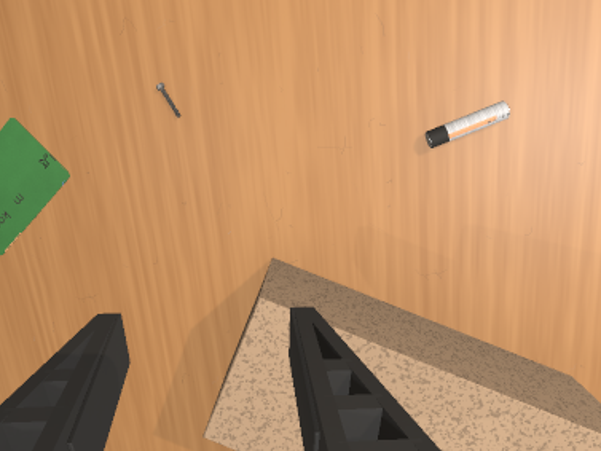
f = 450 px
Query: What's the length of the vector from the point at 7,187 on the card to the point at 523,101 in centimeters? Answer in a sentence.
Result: They're about 33.4 cm apart.
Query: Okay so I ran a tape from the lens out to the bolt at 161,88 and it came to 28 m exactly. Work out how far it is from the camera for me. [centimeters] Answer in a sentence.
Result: That 28 m doesn't fit this picture. I'd estimate 27.9 cm.
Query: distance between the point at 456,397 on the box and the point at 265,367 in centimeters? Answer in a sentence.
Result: They're about 9.7 cm apart.
